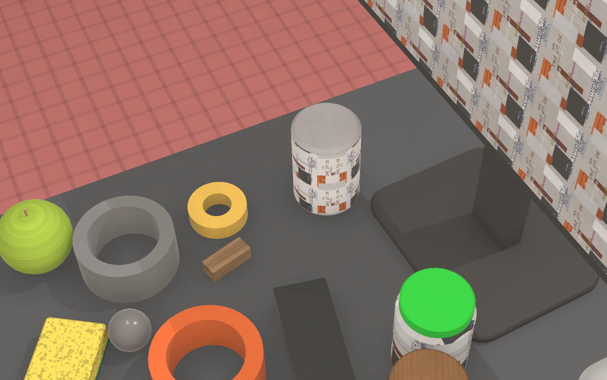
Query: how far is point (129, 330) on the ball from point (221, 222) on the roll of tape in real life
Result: 169 mm.
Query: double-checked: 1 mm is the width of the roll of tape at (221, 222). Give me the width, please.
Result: 1 mm can't be right. It looks like about 64 mm.
